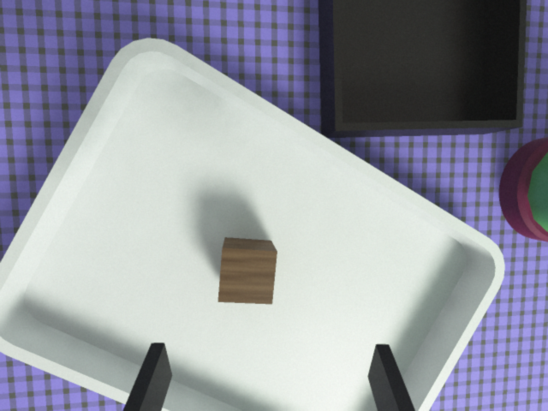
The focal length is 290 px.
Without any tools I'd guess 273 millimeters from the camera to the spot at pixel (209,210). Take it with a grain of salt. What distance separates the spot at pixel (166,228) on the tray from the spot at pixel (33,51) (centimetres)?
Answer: 15.1 centimeters
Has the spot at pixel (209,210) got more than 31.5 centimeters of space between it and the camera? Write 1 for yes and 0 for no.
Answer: 0
